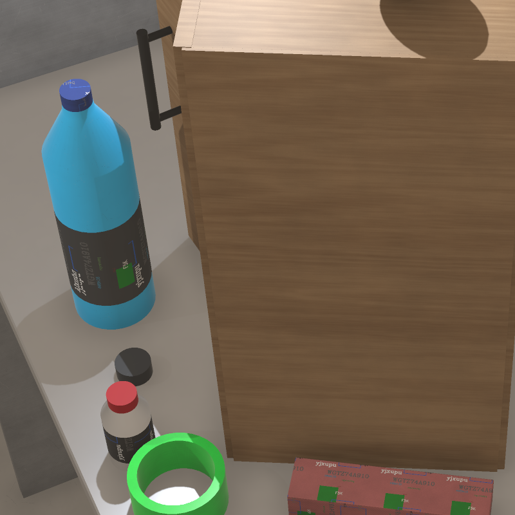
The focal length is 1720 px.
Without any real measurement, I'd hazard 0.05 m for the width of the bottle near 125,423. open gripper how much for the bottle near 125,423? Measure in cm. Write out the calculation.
Depth: about 168.7 cm
Endpoints: (103, 430), (151, 420)
Apparent size = sqrt((151 - 103)^2 + (430 - 420)^2) = 49 px
Actual size = depth * apparent size / focal length = 168.7 * 49 / 1720 = 4.8 cm
